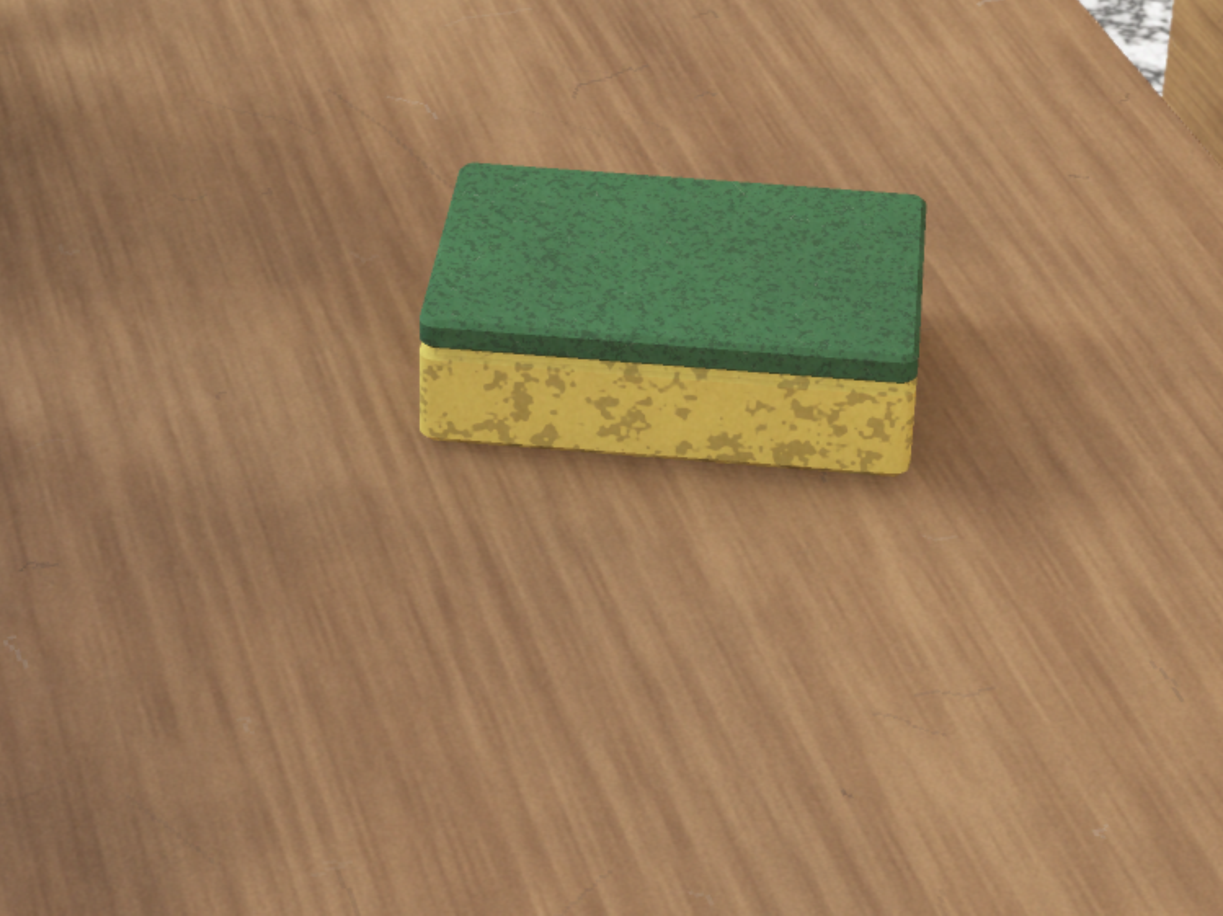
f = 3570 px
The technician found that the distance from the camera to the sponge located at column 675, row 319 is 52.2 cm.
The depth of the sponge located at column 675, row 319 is 52.2 cm.
